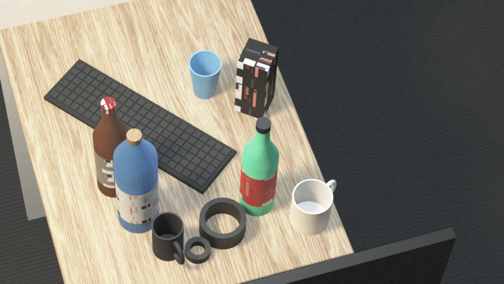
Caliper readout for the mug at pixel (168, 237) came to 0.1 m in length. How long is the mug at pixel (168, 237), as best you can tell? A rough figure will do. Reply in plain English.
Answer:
Based on your figure, 0.1 m.
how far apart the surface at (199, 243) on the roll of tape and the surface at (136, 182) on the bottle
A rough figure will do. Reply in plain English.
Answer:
0.2 m
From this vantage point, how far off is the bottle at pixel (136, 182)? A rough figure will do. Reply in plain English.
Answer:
The depth is 2.5 m.
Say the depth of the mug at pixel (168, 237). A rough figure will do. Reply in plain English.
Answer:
Depth: 2.7 m.
